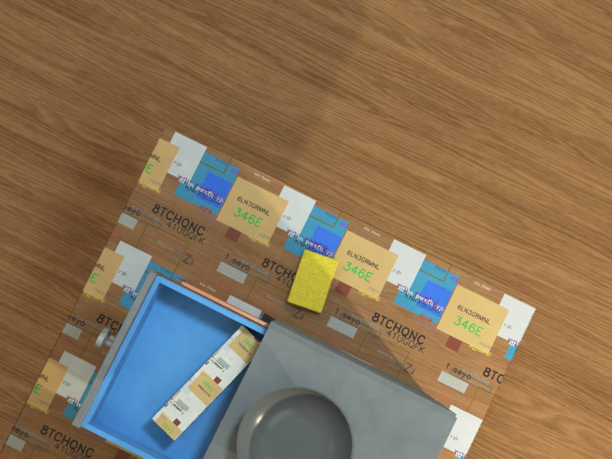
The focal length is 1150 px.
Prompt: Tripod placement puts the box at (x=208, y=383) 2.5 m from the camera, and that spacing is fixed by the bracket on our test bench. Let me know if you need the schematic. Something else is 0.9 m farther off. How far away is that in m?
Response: 3.4 m.

